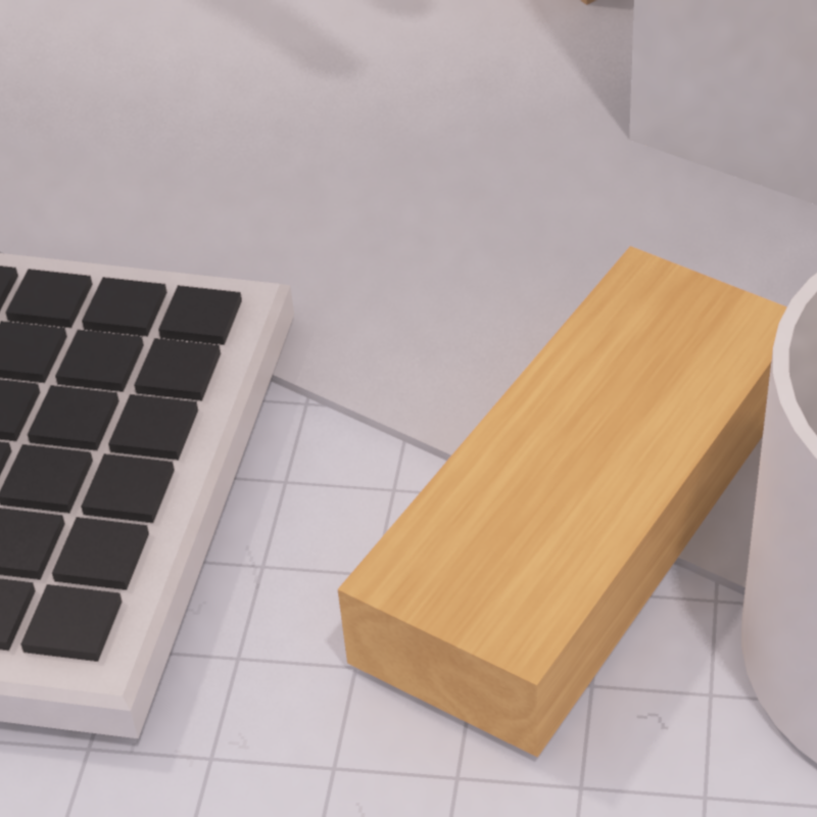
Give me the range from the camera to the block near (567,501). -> Around 41.2 cm.
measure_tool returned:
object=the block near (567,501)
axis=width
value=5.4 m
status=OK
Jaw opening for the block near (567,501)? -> It looks closer to 5.4 cm, so I'd double-check that 5.4 m.
